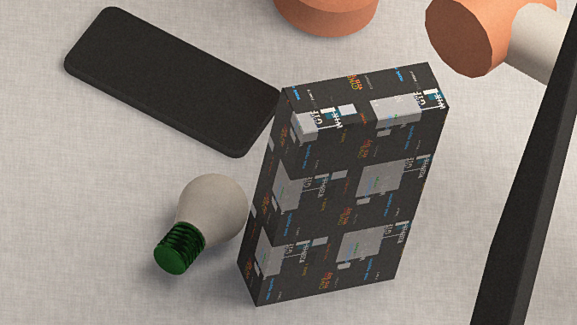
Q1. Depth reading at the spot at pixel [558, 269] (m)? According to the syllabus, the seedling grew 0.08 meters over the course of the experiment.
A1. 2.34 meters, roughly.

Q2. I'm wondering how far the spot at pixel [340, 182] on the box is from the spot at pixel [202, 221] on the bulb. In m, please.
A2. I'd say 0.12 meters.

